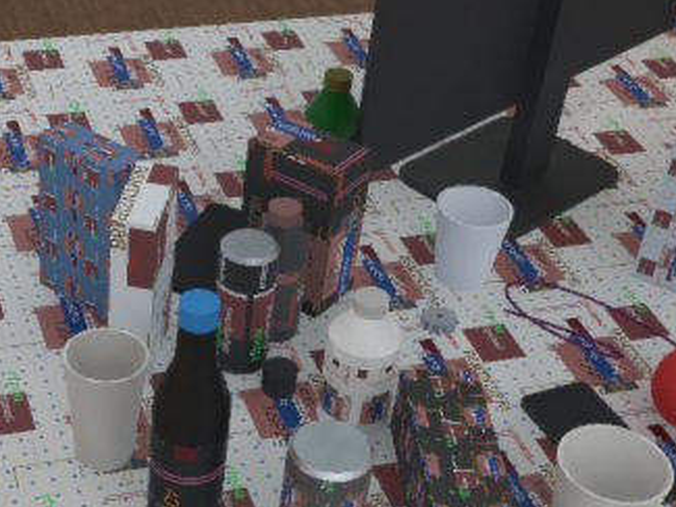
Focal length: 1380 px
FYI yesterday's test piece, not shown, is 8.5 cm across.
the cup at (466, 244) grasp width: 6.4 cm.
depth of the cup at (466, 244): 135.8 cm.
